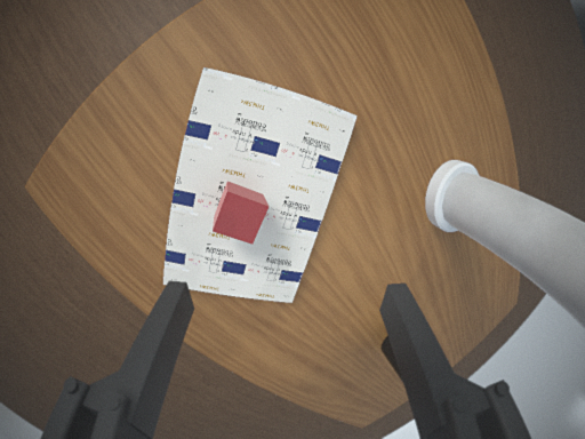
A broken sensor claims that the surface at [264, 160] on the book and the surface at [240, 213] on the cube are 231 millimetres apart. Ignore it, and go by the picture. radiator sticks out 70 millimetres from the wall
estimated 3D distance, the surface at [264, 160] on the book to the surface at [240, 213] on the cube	52 millimetres
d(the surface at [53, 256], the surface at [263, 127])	1445 millimetres
